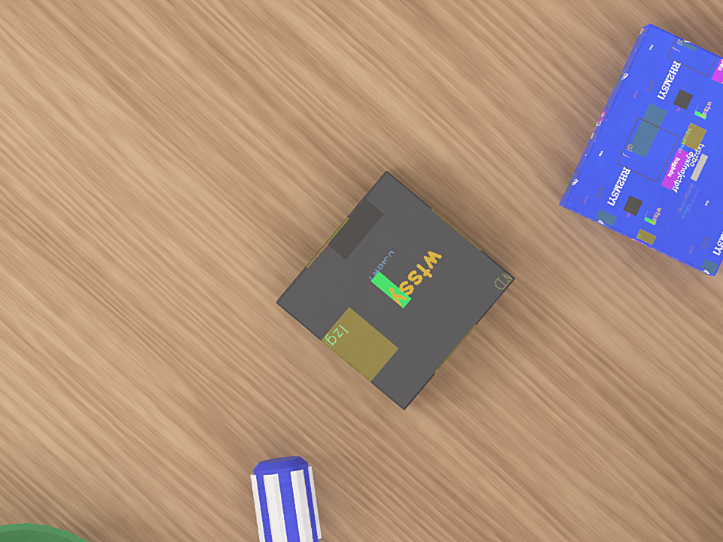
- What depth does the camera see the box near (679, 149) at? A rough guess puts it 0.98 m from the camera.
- Somewhere near 1.21 m.
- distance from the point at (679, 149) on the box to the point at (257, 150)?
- The distance is about 0.19 m.
